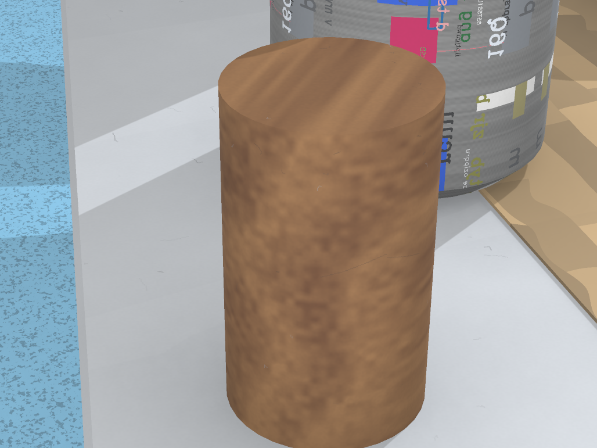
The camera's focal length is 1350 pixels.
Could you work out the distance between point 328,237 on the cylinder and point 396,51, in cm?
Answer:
approximately 4.7 cm
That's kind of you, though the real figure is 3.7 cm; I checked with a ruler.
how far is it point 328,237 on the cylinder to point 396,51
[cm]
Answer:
3.7 cm
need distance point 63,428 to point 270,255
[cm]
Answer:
approximately 92.8 cm
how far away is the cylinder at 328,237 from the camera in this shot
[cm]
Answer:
approximately 20.8 cm
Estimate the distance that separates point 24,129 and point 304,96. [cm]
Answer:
approximately 139.7 cm
